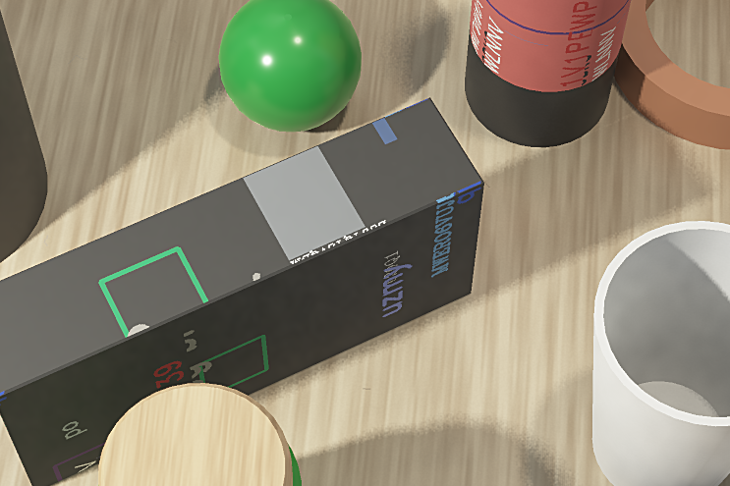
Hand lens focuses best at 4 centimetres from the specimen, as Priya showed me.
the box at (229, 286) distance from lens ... 59 centimetres.
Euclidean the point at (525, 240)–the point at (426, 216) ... 9 centimetres.
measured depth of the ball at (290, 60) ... 67 centimetres.
